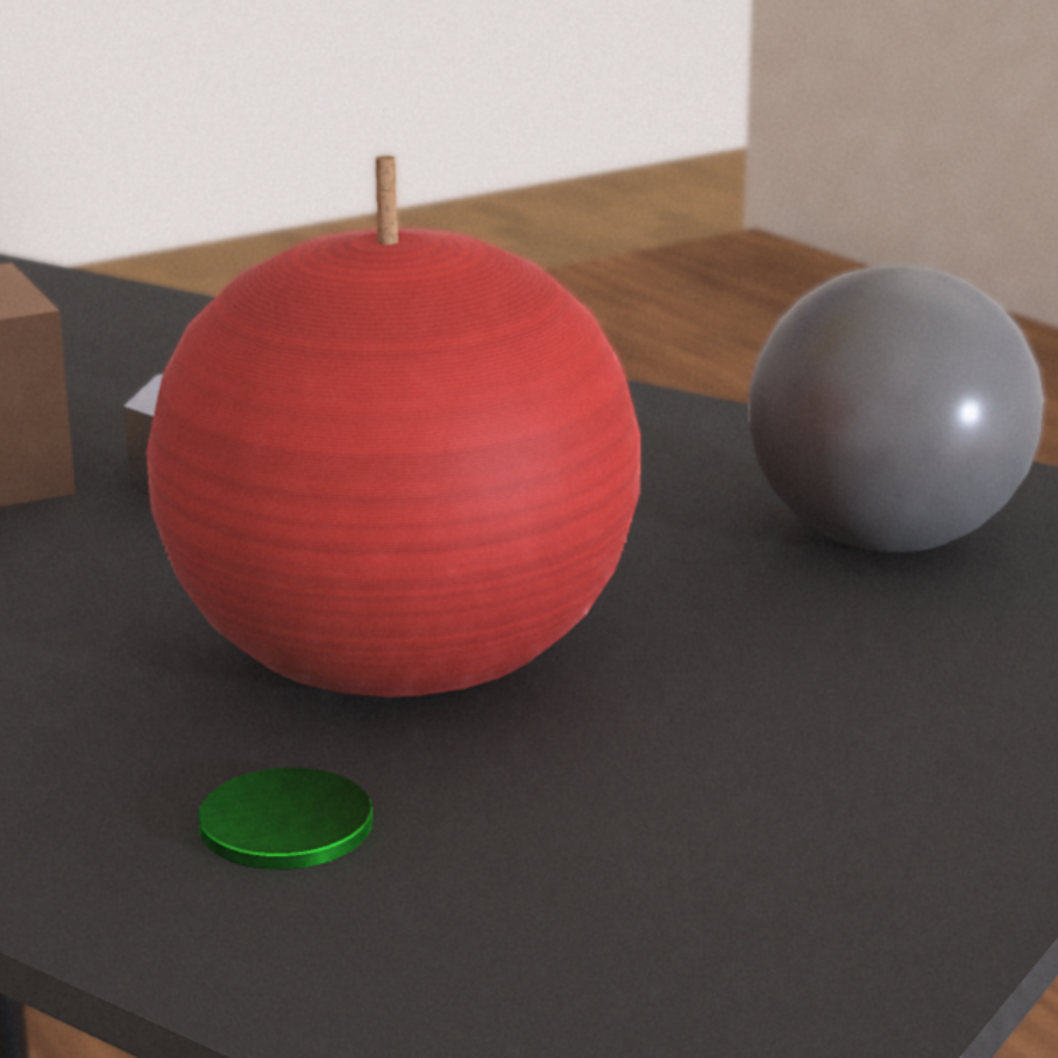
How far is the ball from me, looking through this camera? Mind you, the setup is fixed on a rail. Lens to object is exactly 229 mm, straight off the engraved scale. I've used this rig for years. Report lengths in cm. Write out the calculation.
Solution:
Depth = 22.9 cm (your figure)
No estimate is needed, so the answer is 22.9 cm.
